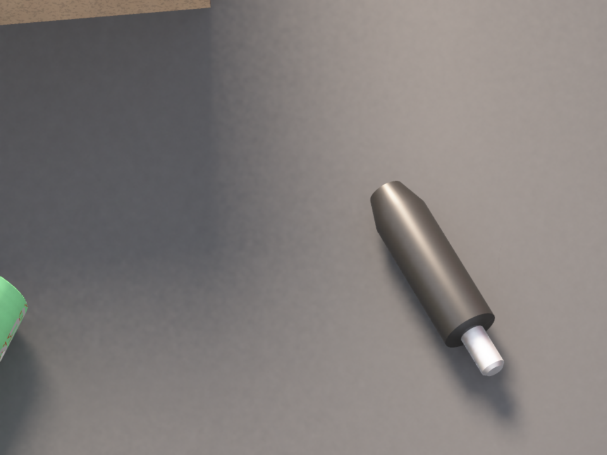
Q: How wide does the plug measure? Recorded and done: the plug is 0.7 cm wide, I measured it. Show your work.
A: True size ≈ 0.7 cm (from the question)
No estimate is needed, so the answer is 0.7 cm.
